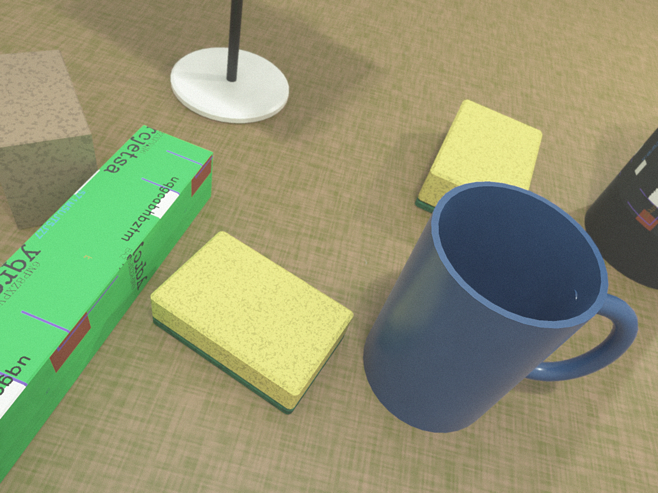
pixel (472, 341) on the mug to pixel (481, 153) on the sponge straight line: 7.9 in
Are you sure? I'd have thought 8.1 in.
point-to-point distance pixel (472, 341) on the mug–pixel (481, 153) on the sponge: 7.9 in
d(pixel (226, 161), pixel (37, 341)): 7.2 in
